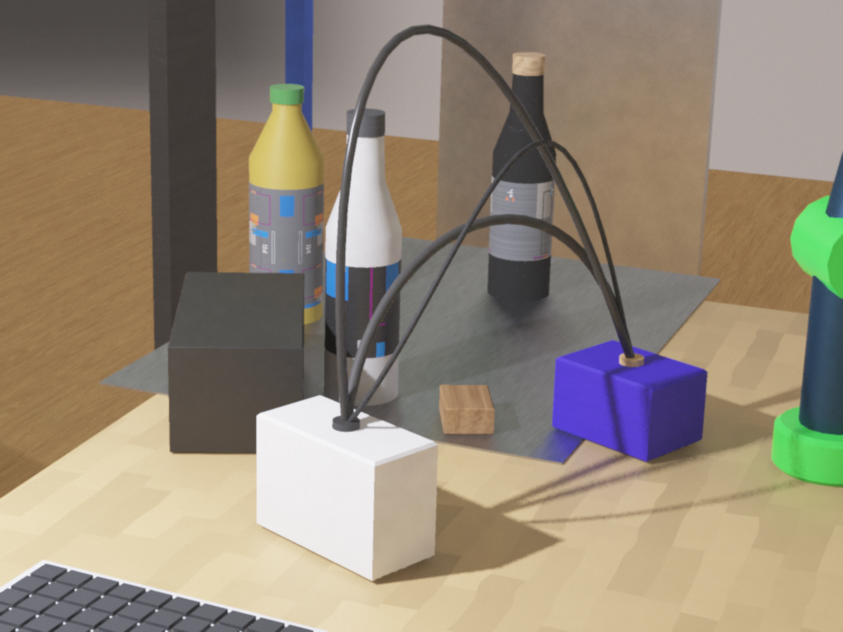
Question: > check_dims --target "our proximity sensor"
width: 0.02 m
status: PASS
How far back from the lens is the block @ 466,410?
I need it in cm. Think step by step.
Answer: Physical size ≈ 4.2 cm
Endpoints: (440, 409), (494, 409)
Apparent size = 494 - 440 = 54 px
Focal length ≈ 1770 px
Distance = focal length × physical size / apparent size = 1770 × 4.2 / 54 = 137.7 cm
